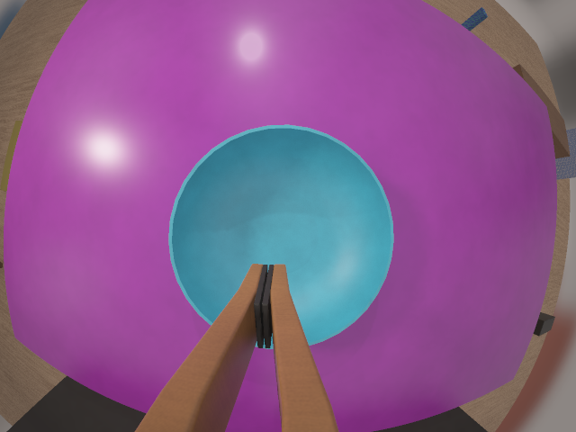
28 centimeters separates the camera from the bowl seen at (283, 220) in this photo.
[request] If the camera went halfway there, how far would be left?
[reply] 14 centimeters
